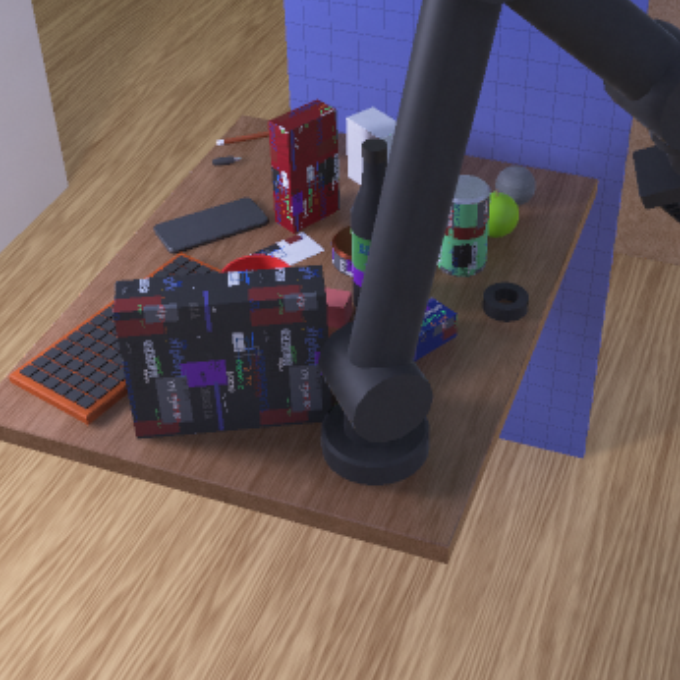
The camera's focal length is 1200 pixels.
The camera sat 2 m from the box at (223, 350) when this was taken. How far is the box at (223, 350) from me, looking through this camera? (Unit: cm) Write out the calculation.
Depth ≈ 200.0 cm, as given
Answer: 200.0 cm
